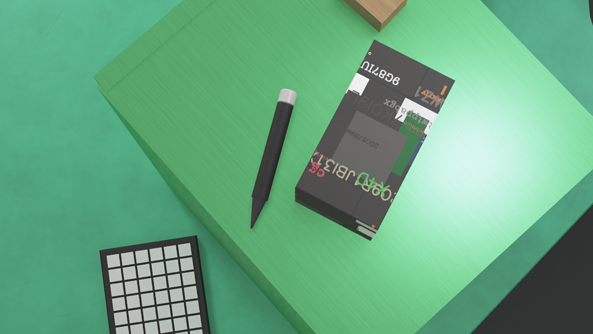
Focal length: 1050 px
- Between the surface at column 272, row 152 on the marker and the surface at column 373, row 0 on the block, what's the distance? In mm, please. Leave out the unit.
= 151
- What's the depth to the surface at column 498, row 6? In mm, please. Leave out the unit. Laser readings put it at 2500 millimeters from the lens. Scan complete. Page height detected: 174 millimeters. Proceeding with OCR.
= 2500
